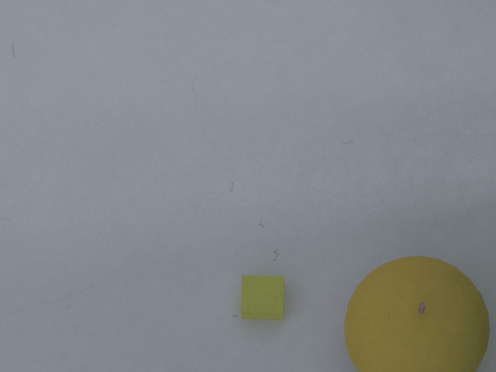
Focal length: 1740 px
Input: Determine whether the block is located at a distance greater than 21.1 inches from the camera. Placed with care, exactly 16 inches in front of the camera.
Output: nope
